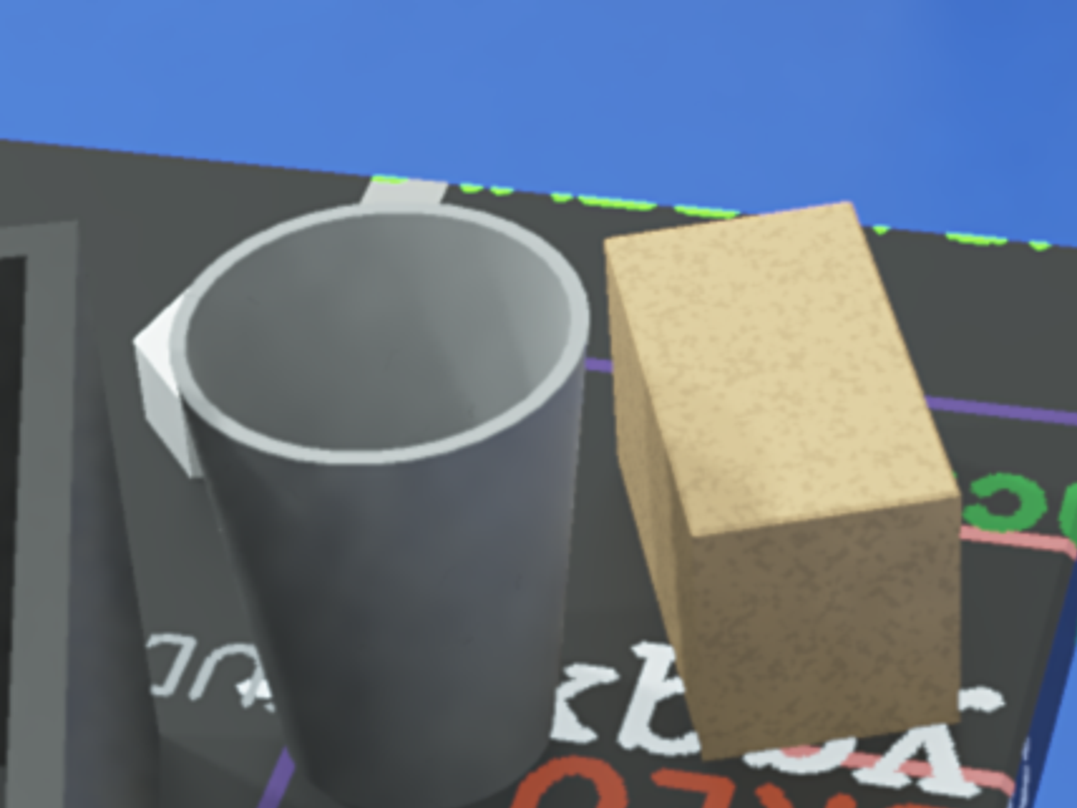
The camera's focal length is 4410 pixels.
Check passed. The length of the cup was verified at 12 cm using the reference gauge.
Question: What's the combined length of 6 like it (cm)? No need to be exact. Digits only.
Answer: 72

